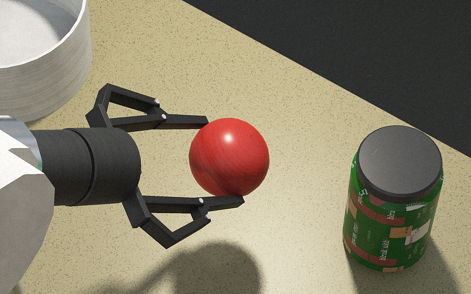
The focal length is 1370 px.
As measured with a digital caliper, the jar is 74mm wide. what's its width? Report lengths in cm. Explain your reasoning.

Actual size = 7.4 cm, as given
There's nothing to calculate: the width is 7.4 cm.
